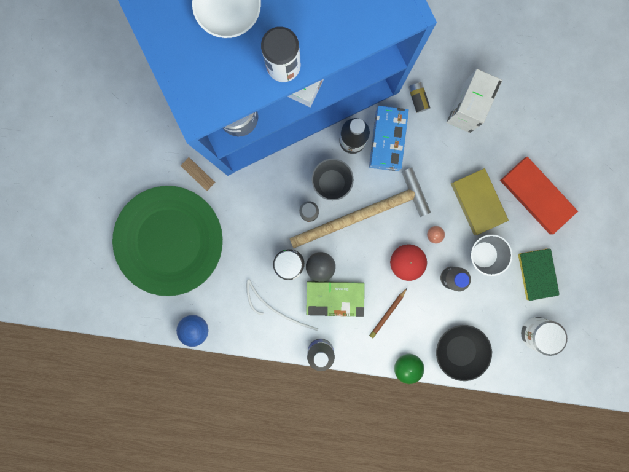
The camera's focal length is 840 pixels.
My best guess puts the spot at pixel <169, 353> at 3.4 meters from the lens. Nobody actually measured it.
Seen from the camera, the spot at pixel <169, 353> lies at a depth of 2.7 meters.
